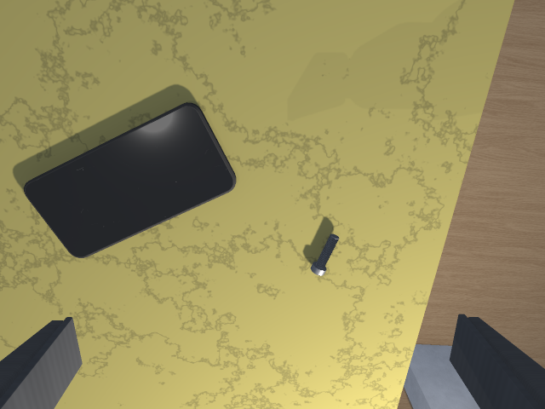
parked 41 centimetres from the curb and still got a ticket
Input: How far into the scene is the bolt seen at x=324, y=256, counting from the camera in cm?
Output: 30 centimetres.
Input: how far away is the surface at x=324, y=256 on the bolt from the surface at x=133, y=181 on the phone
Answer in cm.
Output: 16 centimetres.
